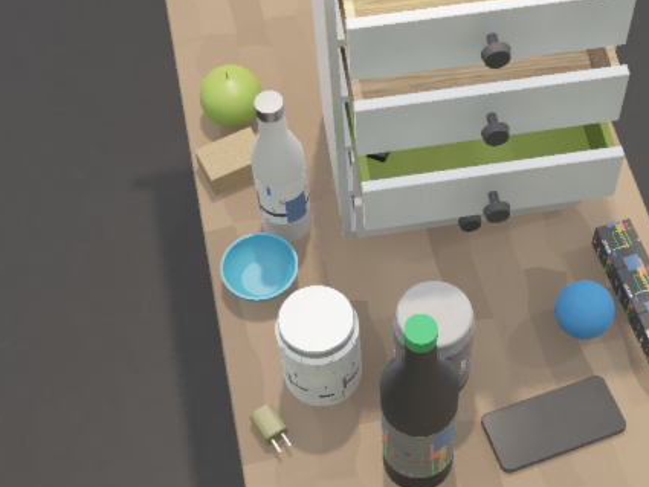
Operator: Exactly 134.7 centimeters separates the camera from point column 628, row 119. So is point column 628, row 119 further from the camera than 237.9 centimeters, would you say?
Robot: no
